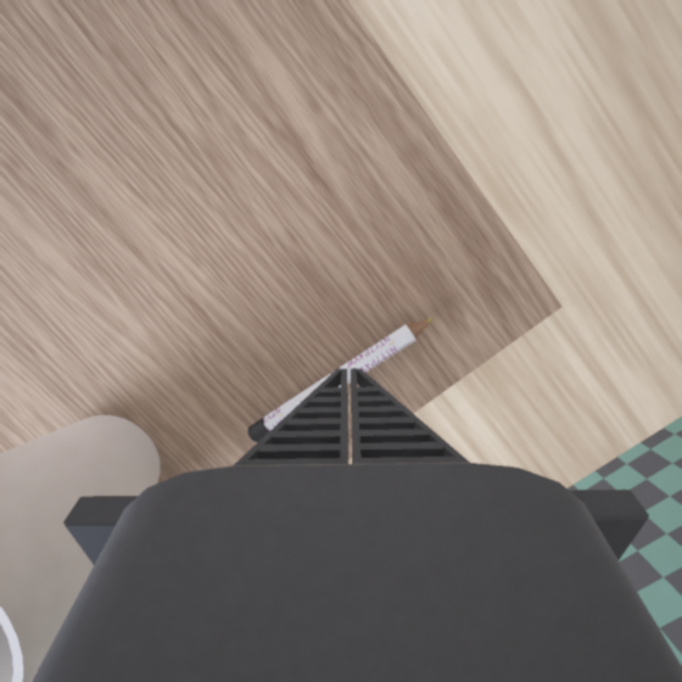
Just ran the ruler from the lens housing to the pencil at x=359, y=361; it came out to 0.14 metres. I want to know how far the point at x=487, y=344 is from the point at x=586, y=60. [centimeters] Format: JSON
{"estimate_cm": 9.9}
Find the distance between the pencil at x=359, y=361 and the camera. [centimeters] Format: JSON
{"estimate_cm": 14}
